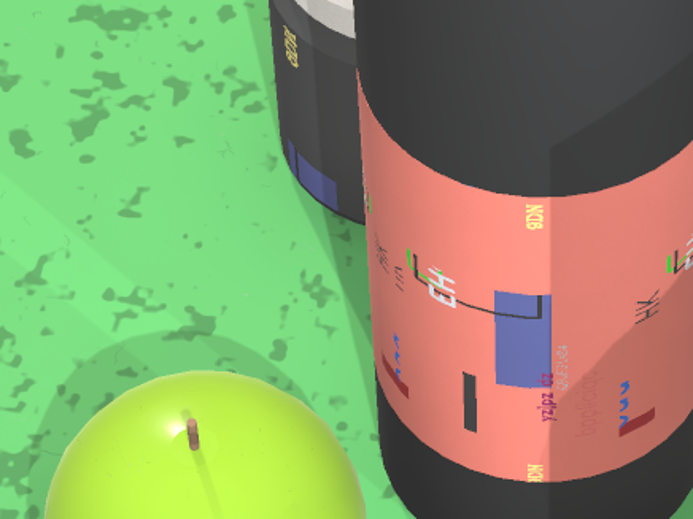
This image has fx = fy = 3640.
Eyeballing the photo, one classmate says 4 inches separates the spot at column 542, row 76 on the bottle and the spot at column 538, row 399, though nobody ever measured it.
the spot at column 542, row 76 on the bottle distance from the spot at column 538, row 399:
5 inches
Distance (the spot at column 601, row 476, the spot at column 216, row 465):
4 inches
